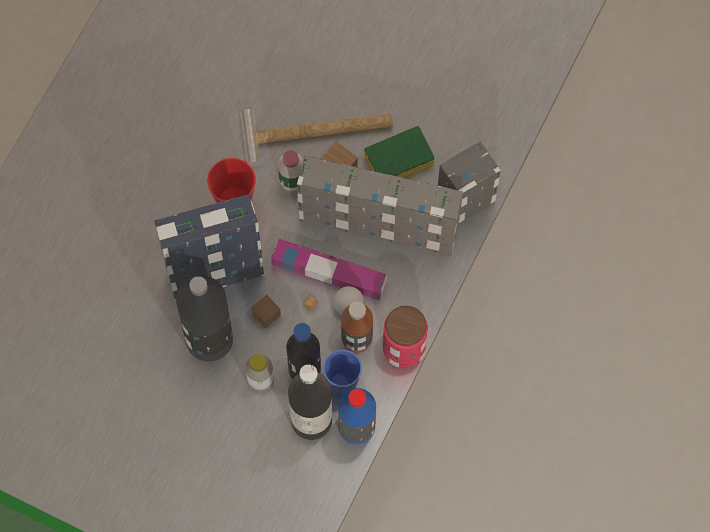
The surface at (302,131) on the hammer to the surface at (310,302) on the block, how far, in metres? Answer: ~0.34 metres.
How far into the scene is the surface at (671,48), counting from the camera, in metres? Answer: ~4.88 metres.
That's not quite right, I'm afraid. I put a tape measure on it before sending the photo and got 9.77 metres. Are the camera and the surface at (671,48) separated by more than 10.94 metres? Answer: No.
